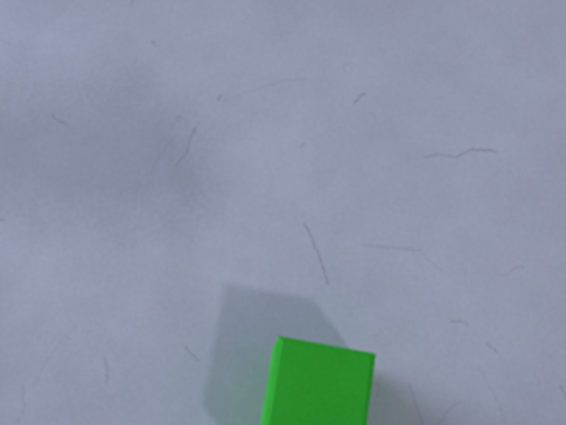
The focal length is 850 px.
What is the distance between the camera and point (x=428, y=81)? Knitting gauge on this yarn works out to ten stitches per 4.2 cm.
23.3 cm
